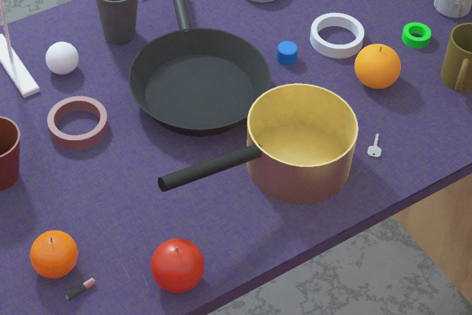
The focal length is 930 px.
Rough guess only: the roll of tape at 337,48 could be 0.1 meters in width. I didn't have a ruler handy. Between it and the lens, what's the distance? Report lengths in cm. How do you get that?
Physical size ≈ 9.6 cm
Edges: (310, 31), (363, 40)
Apparent size = √((363 - 310)² + (40 - 31)²) = 54 px
Depth = focal length · physical size / apparent size = 930 · 9.6 / 54 = 165.3 cm
